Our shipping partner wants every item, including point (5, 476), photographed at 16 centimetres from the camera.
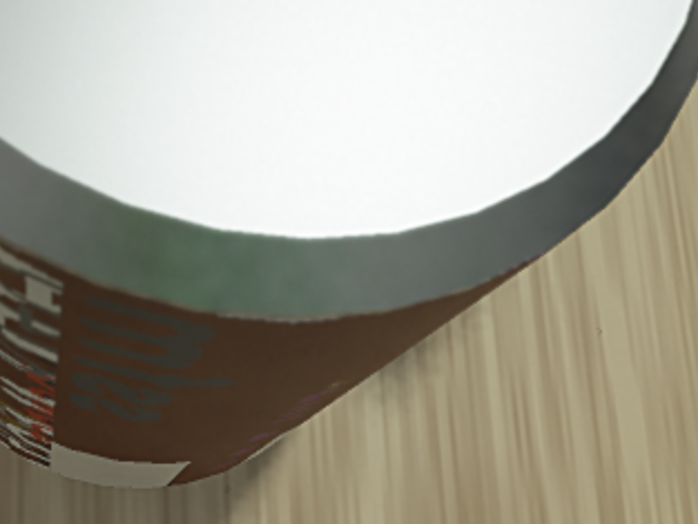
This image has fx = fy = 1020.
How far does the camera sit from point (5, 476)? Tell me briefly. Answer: About 15.7 centimetres.
